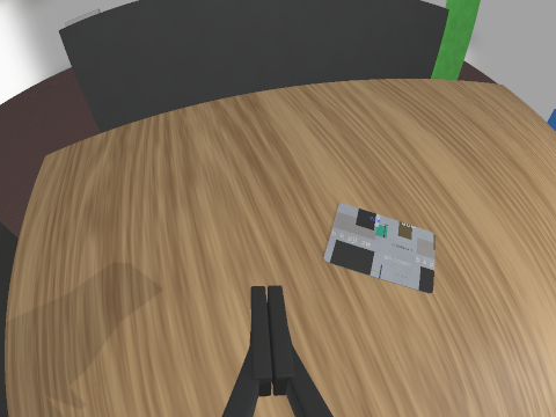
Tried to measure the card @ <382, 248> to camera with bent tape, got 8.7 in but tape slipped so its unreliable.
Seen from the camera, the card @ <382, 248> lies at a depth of 7.1 in.
